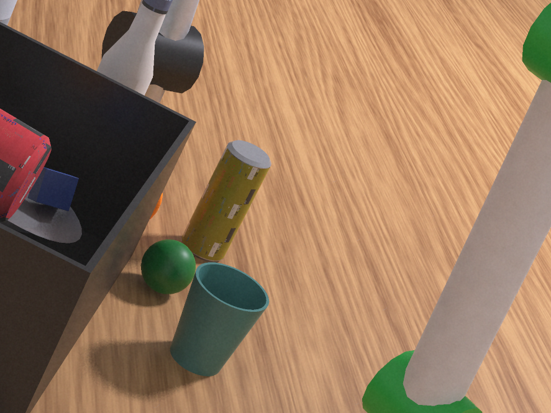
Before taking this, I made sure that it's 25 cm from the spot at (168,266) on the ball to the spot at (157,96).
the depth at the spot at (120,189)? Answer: 114.8 cm from the camera.
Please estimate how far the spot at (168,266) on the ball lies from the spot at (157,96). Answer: I get 25 cm.
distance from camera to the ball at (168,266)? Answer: 111.3 cm.
